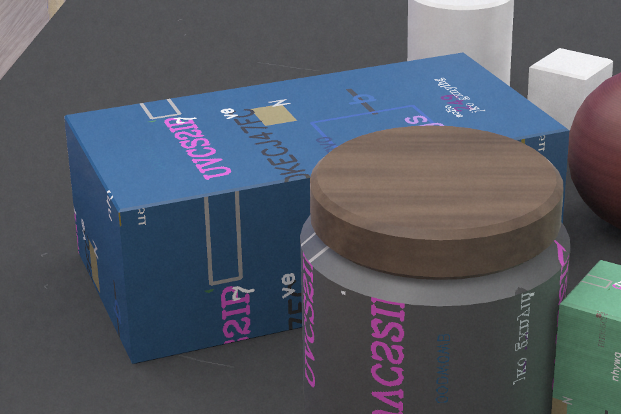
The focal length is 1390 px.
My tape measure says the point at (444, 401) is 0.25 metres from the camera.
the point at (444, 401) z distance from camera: 0.25 metres
